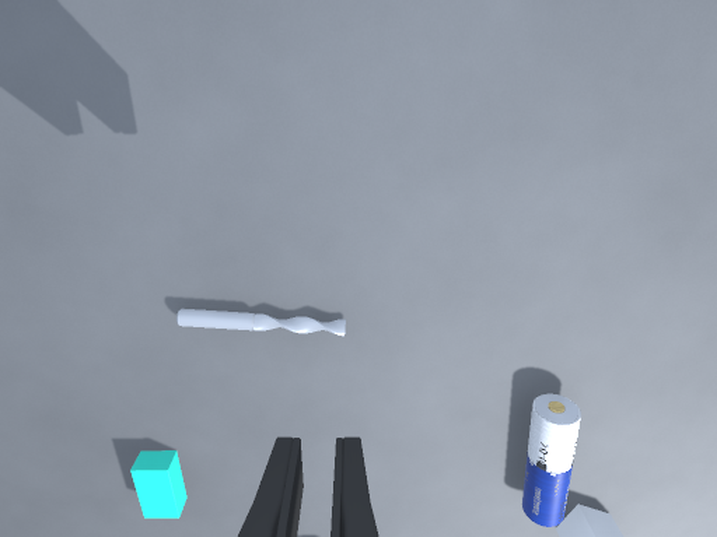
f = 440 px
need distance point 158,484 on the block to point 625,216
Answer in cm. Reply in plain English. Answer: Straight line: 24.8 centimetres.
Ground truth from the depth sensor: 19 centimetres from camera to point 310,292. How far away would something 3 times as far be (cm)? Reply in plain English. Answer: It works out to 57 centimetres.
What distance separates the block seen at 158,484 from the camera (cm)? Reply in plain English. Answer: The depth is 21.8 centimetres.
